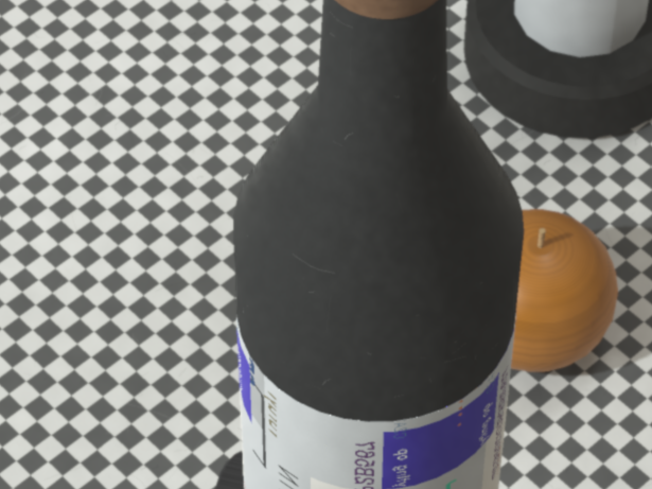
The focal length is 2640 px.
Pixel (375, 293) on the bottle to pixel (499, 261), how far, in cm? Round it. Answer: Approximately 4 centimetres.
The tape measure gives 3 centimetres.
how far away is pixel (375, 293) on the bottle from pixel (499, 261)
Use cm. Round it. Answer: I get 3 centimetres.
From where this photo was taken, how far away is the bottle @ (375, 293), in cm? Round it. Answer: Depth: 55 centimetres.
